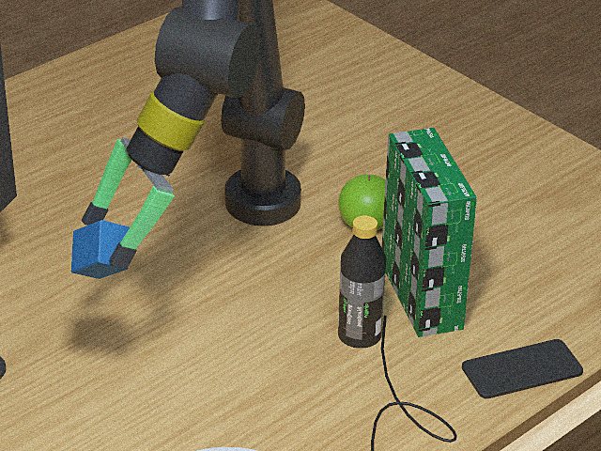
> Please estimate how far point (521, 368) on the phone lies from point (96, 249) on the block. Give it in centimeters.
57 centimetres.
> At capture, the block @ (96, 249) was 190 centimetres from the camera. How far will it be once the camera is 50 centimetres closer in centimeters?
140 centimetres.
